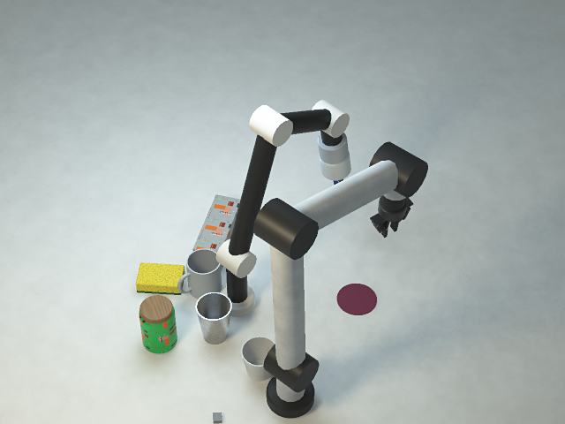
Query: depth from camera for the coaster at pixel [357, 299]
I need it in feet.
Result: The camera is 8.7 ft from the coaster at pixel [357, 299].
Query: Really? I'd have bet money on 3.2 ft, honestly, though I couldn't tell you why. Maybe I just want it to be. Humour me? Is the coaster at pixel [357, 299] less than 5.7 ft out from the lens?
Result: No.
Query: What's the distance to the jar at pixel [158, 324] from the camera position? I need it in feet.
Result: That's 8.1 ft.
